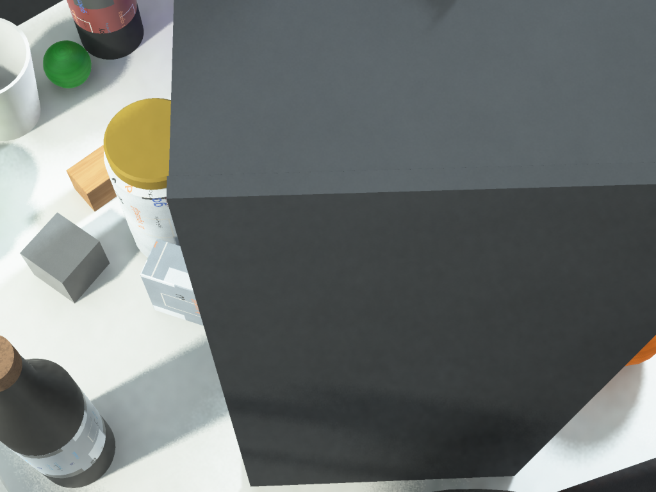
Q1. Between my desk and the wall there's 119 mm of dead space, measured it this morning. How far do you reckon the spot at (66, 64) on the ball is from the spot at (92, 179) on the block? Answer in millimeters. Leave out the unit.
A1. 119

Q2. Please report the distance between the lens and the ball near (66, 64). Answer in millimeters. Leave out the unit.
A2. 853

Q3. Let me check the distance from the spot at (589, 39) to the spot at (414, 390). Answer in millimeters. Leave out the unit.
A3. 240

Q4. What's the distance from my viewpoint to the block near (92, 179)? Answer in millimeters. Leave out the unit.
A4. 811

